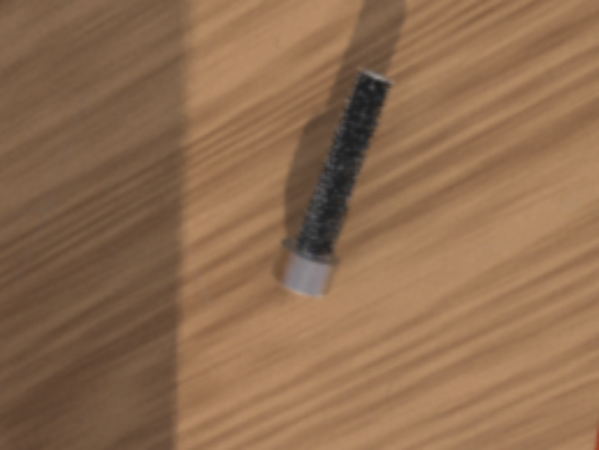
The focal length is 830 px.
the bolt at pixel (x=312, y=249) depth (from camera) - 6.3in.
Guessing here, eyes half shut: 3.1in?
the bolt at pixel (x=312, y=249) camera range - 6.3in.
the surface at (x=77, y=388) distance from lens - 7.5in.
